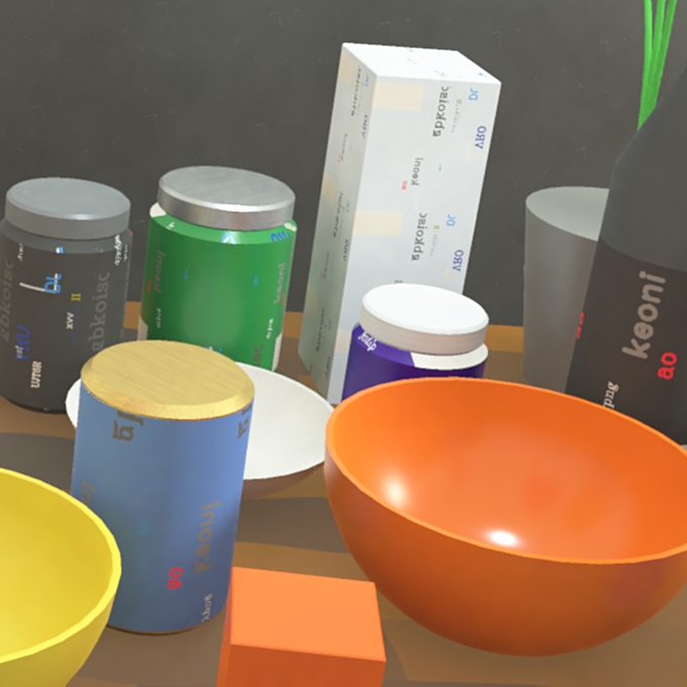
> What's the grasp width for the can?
Roughly 72 millimetres
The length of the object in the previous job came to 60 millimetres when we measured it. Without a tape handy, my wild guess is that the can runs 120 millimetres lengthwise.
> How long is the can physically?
Roughly 126 millimetres
